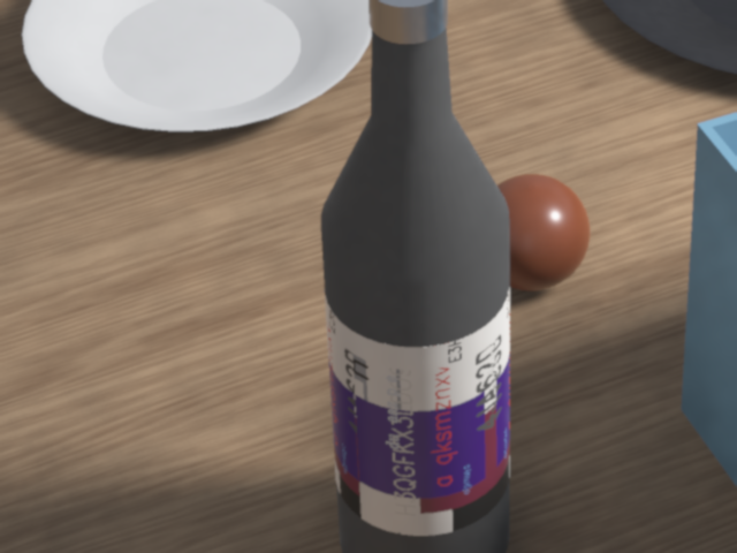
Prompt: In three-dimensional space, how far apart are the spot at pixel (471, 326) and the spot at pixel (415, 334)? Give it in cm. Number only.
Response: 2.4

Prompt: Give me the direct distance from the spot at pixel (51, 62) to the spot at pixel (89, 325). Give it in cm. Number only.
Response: 19.2

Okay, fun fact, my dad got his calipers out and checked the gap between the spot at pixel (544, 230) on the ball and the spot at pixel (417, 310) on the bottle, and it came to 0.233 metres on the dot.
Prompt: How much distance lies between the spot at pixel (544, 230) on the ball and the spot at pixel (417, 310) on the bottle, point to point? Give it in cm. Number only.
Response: 23.3

